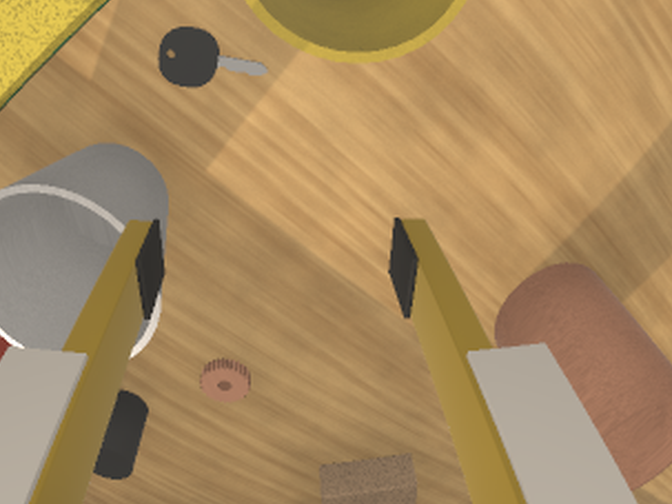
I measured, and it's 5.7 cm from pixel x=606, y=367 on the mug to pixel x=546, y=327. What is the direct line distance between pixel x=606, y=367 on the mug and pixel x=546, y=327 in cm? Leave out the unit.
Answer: 5.7
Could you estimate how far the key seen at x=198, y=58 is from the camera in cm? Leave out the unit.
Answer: 26.8
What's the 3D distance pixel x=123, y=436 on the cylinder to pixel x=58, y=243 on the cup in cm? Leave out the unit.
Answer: 15.6
